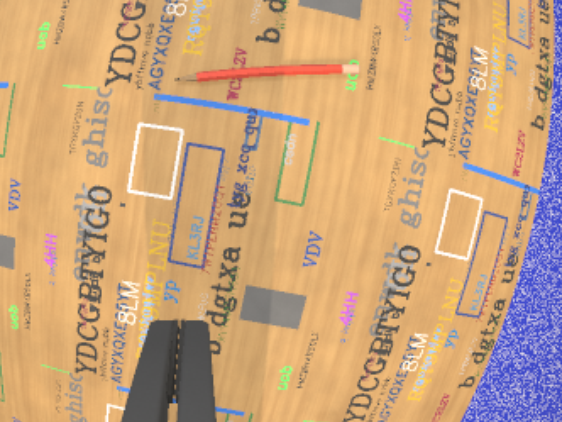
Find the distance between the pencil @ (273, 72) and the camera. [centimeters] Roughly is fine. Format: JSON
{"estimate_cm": 28}
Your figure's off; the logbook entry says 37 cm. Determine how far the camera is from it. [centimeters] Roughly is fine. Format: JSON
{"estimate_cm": 37}
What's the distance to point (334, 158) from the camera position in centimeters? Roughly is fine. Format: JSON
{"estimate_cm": 40}
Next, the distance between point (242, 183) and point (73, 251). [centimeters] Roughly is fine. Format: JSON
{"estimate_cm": 20}
